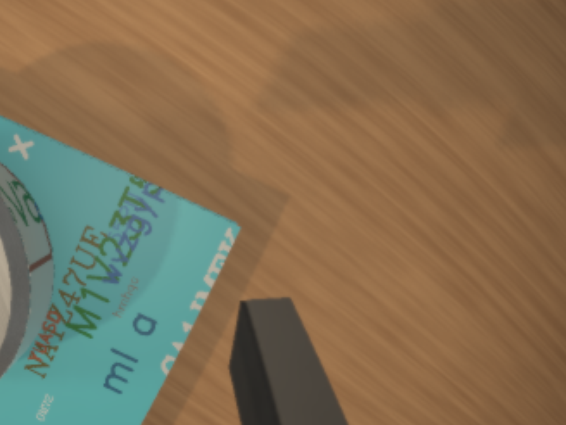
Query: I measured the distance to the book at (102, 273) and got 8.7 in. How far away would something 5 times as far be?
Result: 43.5 in
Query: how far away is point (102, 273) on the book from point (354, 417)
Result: ~5.9 in
